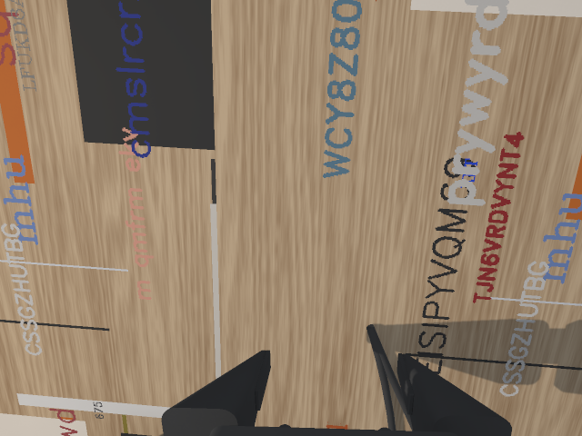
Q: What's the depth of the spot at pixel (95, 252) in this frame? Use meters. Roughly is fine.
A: 0.22m.
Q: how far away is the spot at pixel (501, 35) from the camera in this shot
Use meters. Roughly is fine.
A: 0.16m.
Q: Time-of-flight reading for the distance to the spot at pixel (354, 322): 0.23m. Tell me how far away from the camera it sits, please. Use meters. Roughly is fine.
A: 0.23m.
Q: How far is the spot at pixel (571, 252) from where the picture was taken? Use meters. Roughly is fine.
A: 0.2m.
